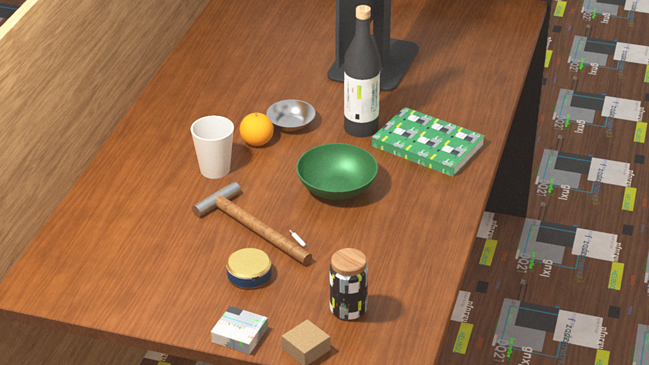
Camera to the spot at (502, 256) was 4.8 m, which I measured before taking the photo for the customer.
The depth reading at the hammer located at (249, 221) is 3.4 m.
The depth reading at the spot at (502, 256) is 4.8 m.
